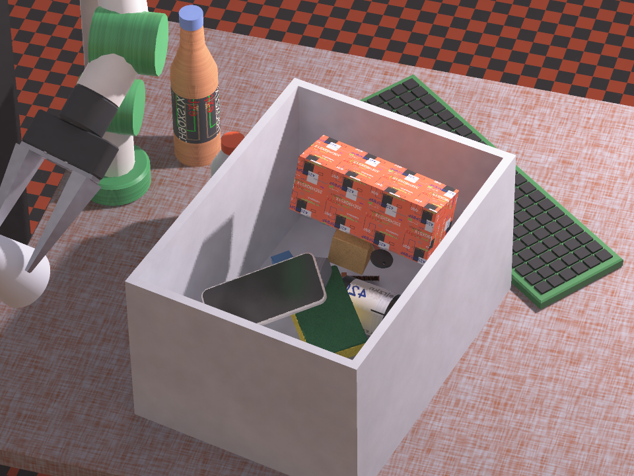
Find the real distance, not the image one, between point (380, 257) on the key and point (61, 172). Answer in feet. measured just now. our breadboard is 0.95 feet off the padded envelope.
It comes to 5 feet.
